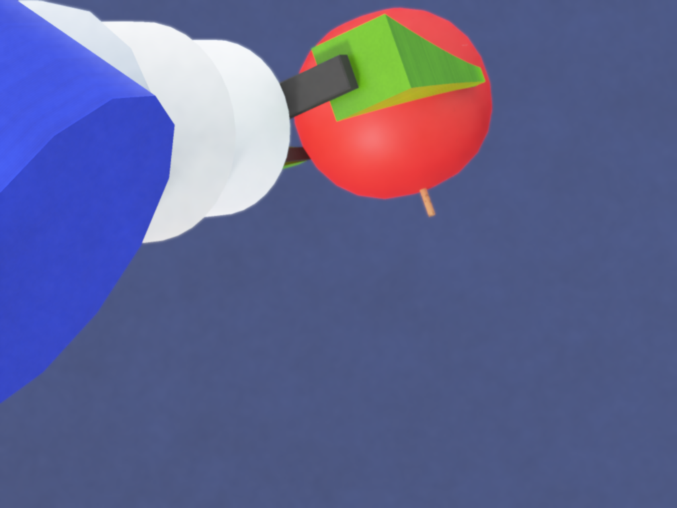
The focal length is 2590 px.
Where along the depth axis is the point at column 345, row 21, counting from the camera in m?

2.132

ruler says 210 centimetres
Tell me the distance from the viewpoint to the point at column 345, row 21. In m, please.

2.1

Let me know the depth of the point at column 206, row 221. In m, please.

2.018

